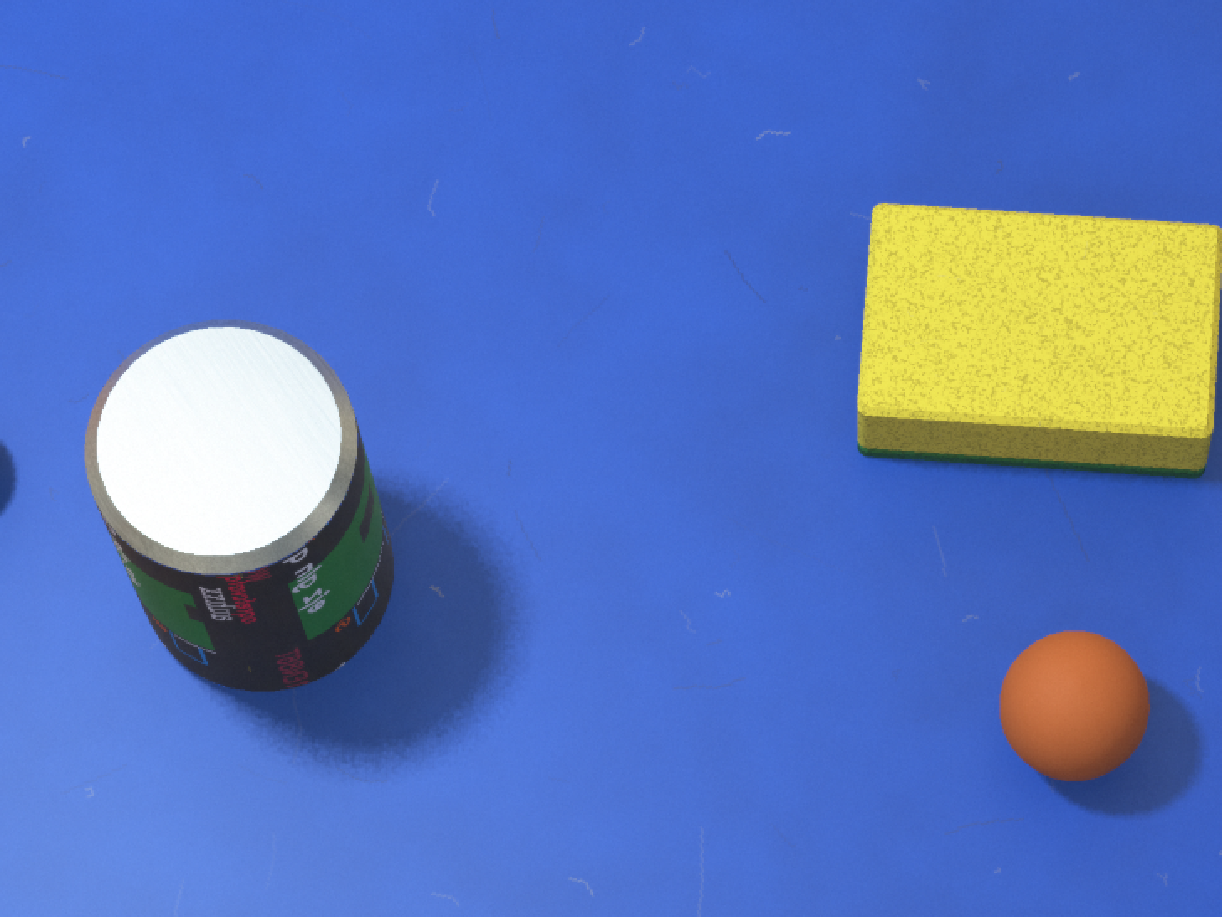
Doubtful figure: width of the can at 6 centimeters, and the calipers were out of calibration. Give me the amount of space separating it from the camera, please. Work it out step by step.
Physical size ≈ 7.1 cm
Edge pixels: (115, 548), (367, 464)
Size in pixels = √((367 − 115)² + (548 − 464)²) = 266 px
Focal length ≈ 4700 px
Distance = focal length × physical size / size in pixels = 4700 × 7.1 / 266 = 125.5 cm
